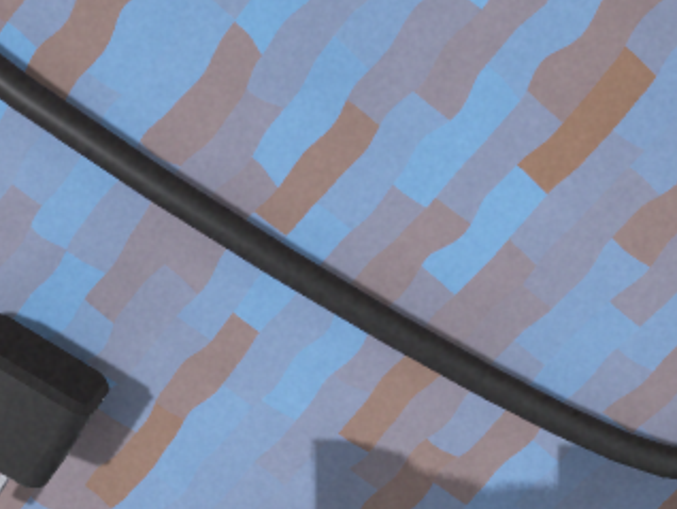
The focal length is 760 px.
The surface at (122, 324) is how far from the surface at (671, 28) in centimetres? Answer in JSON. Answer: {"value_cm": 11.9}
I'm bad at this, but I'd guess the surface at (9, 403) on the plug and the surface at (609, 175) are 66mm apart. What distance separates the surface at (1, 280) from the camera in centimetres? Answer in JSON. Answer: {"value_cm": 15.3}
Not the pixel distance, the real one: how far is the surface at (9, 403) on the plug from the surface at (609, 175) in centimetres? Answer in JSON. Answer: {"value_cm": 12.2}
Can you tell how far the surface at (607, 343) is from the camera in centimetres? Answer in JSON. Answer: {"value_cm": 15.4}
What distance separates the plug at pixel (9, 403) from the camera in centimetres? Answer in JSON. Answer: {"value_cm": 14.1}
